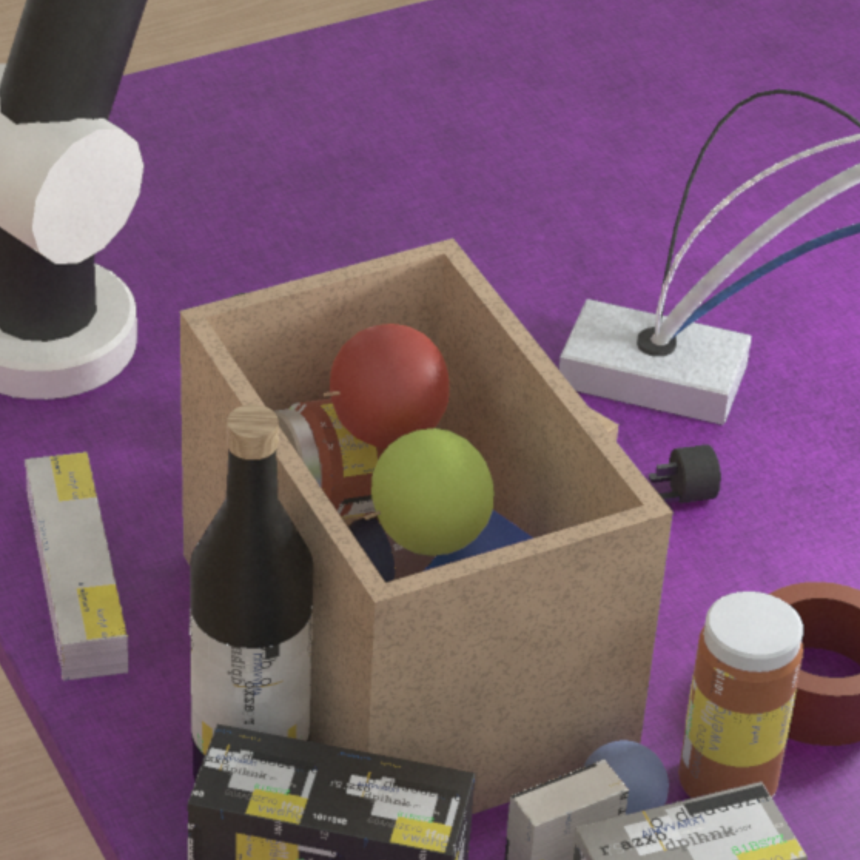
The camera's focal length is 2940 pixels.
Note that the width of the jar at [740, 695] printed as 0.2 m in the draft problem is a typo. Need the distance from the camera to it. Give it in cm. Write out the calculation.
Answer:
True size ~ 6.4 cm
Edge pixels: (690, 689), (792, 705)
Apparent size = sqrt((792 - 690)**2 + (705 - 689)**2) = 103 px
Depth = focal length * true size / apparent size = 2940 * 6.4 / 103 = 182.7 cm
